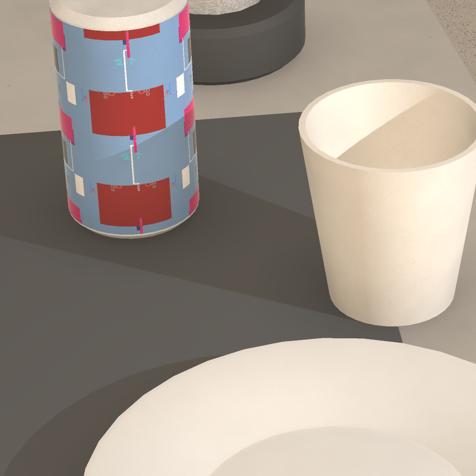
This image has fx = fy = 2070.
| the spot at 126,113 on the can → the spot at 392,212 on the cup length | 5.9 in. |
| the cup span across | 2.9 in. |
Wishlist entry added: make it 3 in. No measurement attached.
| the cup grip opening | 2.9 in. |
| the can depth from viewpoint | 38.7 in. |
